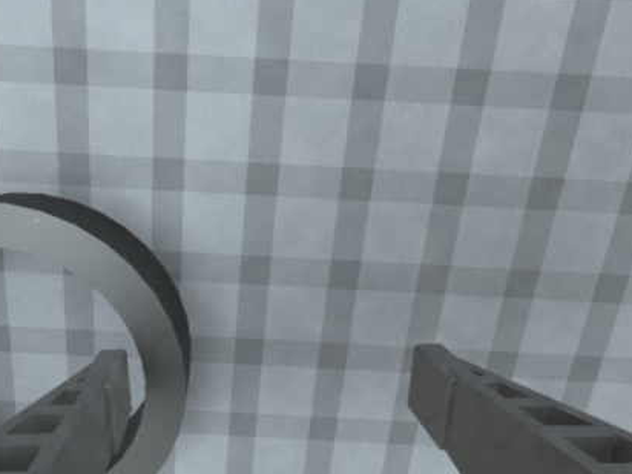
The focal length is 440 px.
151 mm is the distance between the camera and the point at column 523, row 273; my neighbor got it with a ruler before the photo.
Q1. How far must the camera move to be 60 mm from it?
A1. That comes to 91 mm.

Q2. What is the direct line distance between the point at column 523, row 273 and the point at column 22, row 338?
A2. Straight line: 155 mm.

